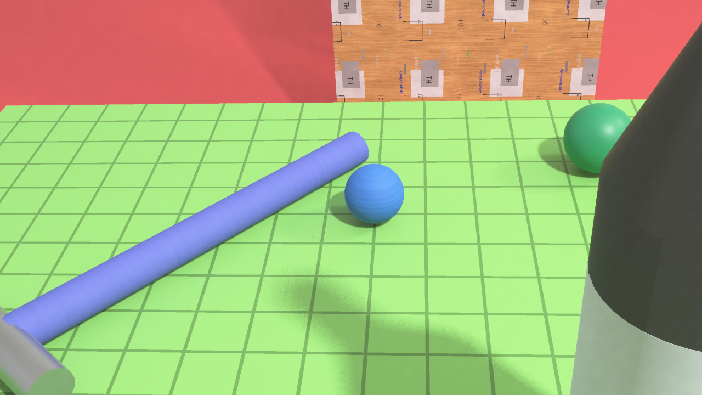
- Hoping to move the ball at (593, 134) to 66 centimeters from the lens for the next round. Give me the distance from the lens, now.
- 59.3 centimeters
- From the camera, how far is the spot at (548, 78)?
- 183.9 centimeters
